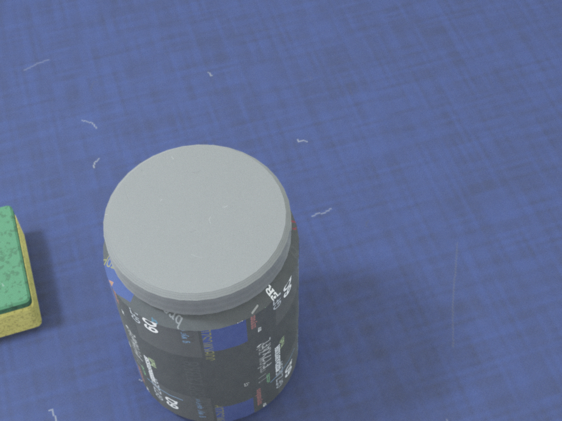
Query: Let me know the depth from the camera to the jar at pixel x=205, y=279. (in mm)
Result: approximately 339 mm
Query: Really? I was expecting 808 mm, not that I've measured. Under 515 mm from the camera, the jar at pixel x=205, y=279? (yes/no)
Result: yes
